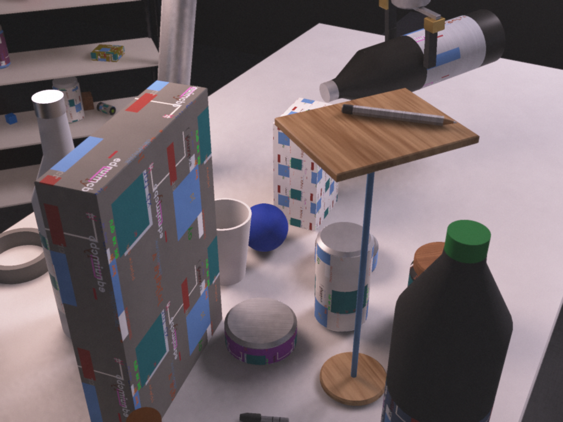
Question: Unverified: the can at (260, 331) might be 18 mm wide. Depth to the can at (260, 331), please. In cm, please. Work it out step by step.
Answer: True size ≈ 8.2 cm
Opposite edges: (224, 331), (296, 331)
Size in pixels = 296 - 224 = 72 px
Focal length ≈ 700 px
Depth = focal length × true size / size in pixels = 700 × 8.2 / 72 = 79.7 cm
